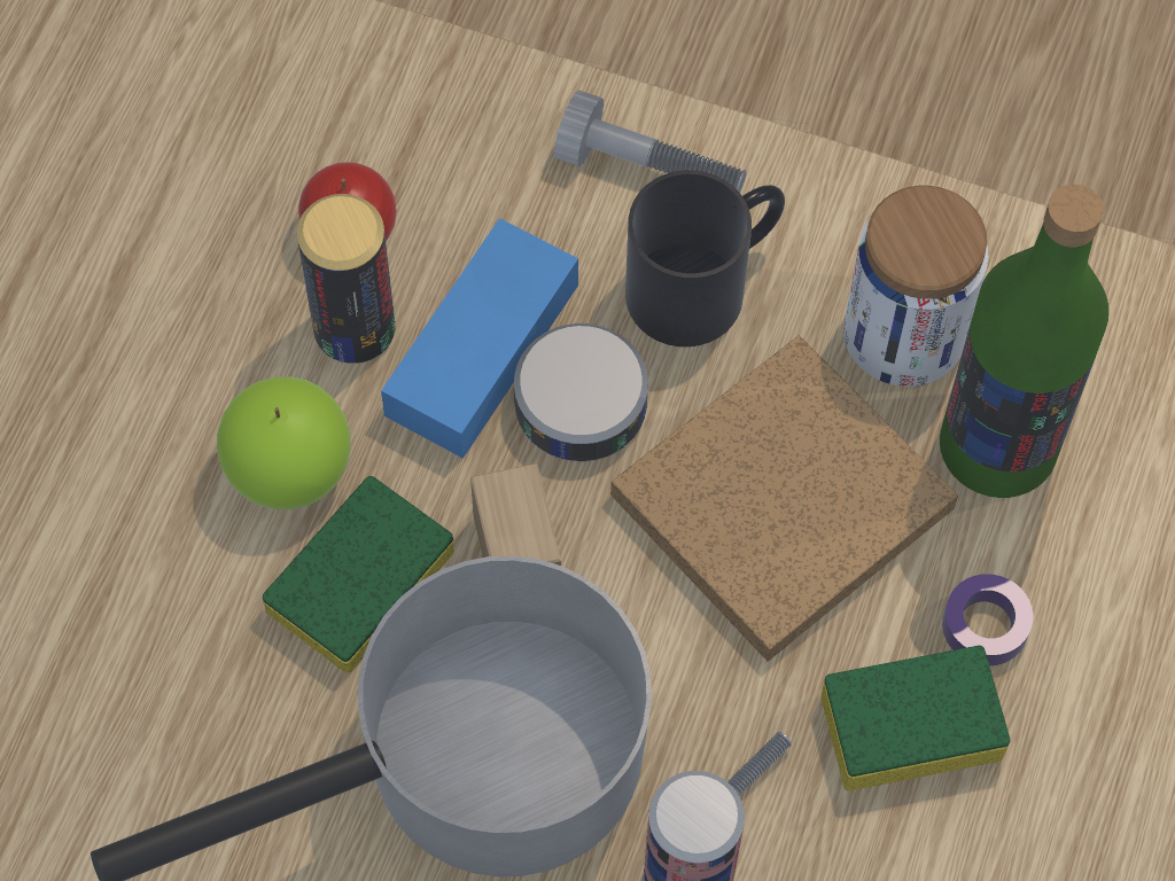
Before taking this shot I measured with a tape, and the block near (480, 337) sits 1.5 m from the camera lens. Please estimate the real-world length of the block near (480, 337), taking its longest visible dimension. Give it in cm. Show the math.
Depth = 150.0 cm (as stated)
Edges: (416, 433), (544, 241)
Span in the image = sqrt((544 - 416)**2 + (433 - 241)**2) = 231 px
Focal length ~ 2840 px
Actual span = depth * span in the image / focal length = 150.0 * 231 / 2840 = 12.2 cm
